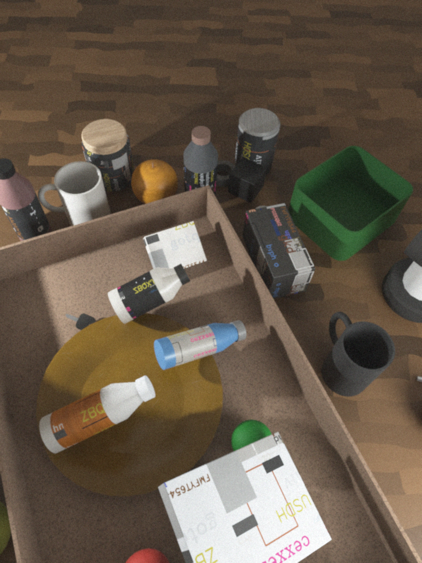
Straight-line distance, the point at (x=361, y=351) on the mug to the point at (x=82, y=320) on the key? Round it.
0.42 m
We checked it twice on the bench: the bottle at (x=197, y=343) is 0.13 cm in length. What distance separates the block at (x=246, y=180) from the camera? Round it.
Maybe 0.8 m.
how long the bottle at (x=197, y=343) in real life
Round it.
That 0.13 cm doesn't fit this picture. I'd estimate 0.13 m.
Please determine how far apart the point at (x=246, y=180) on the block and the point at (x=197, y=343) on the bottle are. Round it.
0.34 m
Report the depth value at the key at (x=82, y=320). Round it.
Roughly 0.69 m from the viewpoint.
